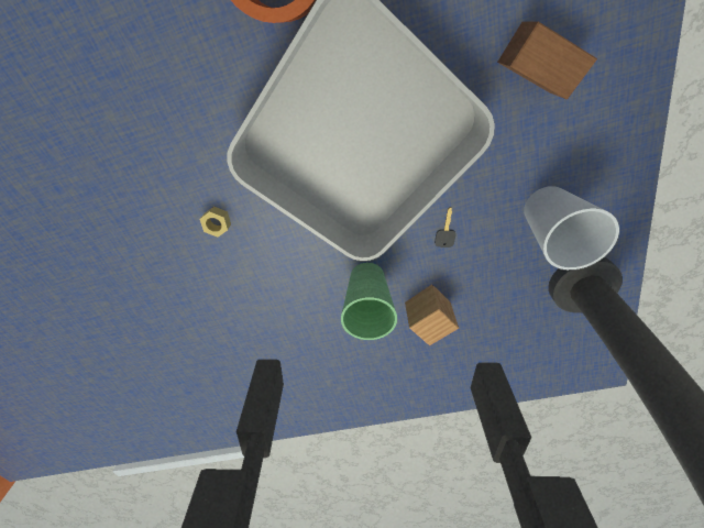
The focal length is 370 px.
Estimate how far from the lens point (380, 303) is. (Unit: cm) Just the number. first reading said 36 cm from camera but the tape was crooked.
52.1
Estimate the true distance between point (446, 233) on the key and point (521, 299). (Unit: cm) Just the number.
17.2
